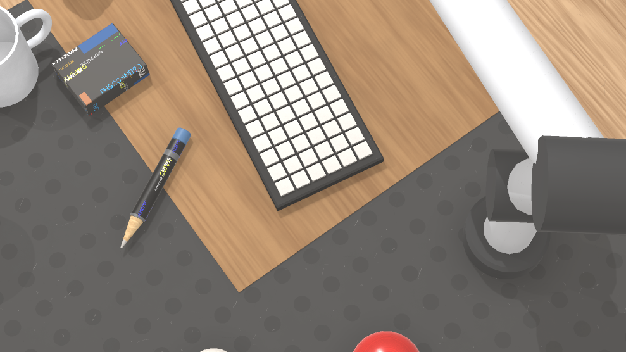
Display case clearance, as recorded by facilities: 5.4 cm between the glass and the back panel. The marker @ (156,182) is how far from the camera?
Approximately 123.4 cm
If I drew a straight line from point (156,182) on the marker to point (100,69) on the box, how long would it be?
Approximately 14.8 cm
